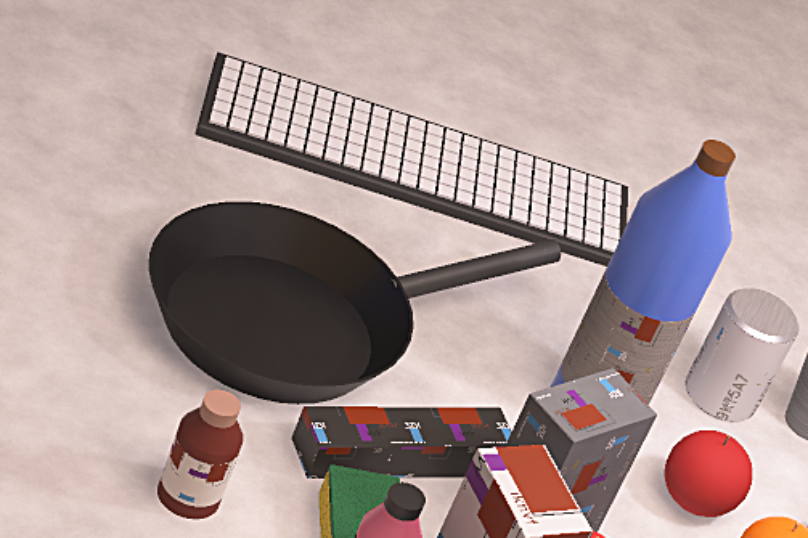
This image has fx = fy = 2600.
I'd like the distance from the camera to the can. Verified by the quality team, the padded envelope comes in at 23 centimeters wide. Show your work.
Physical size ≈ 7.2 cm
Edges: (706, 336), (775, 372)
Size in pixels = √((775 − 706)² + (372 − 336)²) = 78 px
Distance = focal length × physical size / size in pixels = 2600 × 7.2 / 78 = 240.0 cm
